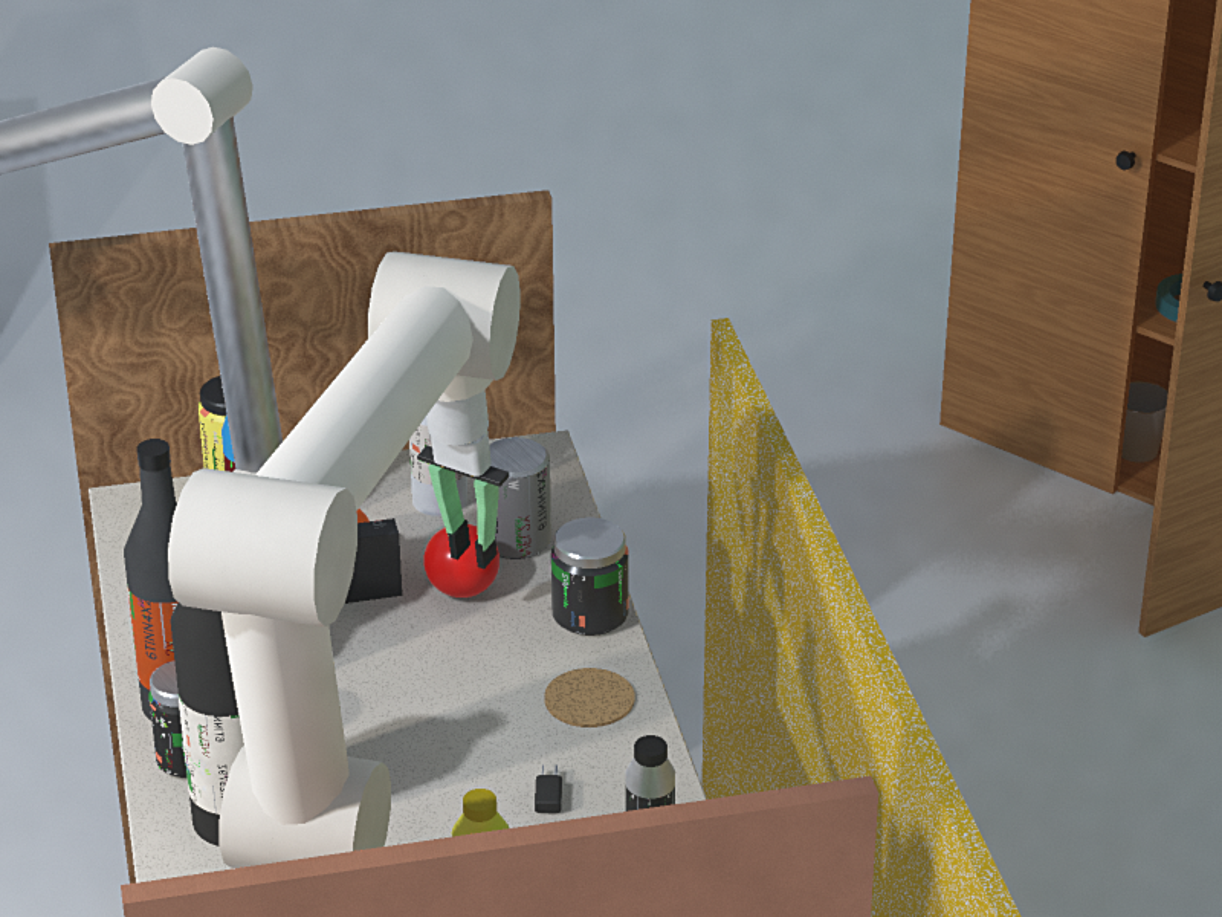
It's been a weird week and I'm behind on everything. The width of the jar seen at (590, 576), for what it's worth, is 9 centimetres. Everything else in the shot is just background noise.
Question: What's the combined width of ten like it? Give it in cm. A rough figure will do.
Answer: 90 centimetres

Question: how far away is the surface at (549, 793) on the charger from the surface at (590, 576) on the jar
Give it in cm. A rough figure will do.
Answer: roughly 31 centimetres

